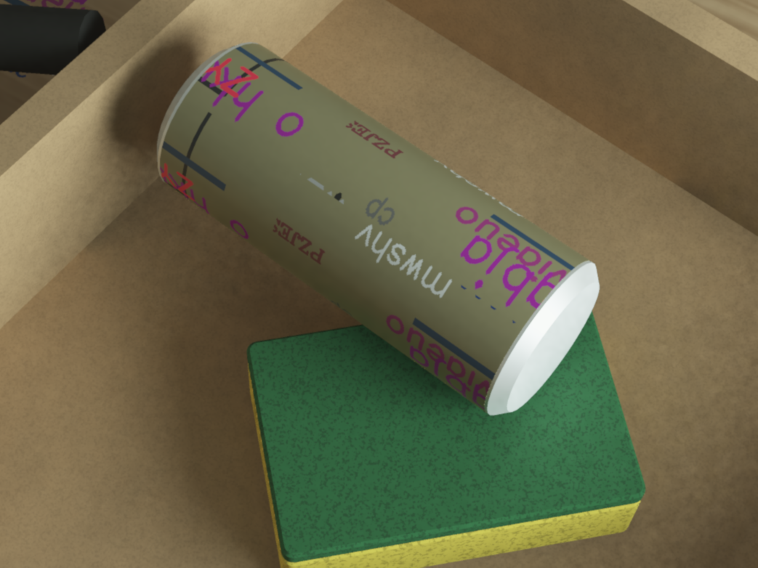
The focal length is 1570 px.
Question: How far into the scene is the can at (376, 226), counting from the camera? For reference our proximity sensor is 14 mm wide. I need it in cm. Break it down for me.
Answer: Physical size ≈ 5.2 cm
Opposite edges: (323, 296), (420, 149)
Apparent size = sqrt((420 - 323)^2 + (296 - 149)^2) = 176 px
Distance from the camera = focal length * physical size / apparent size = 1570 * 5.2 / 176 = 46.4 cm
